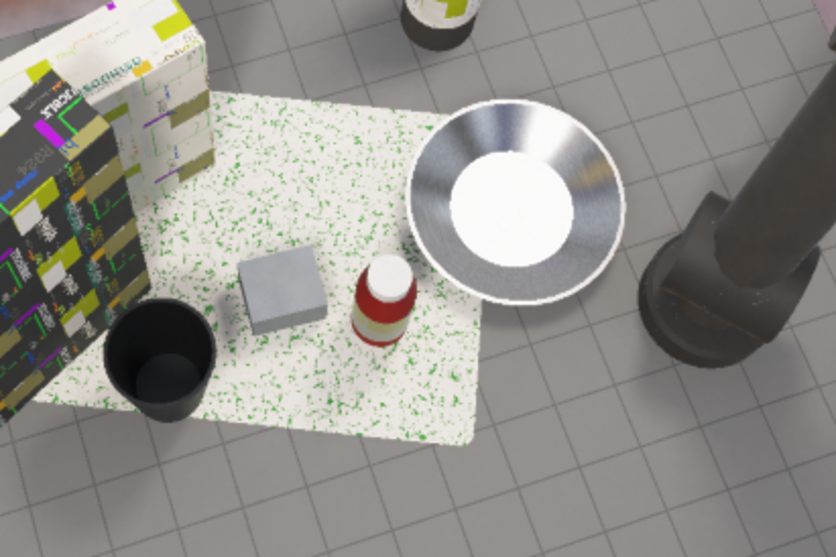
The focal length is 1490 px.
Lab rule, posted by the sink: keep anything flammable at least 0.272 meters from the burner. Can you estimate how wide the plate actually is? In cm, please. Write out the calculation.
Depth ≈ 112.9 cm
Edge pixels: (407, 202), (623, 202)
Size in pixels = 623 − 407 = 216 px
True size = depth × size in pixels / focal length = 112.9 × 216 / 1490 = 16.4 cm
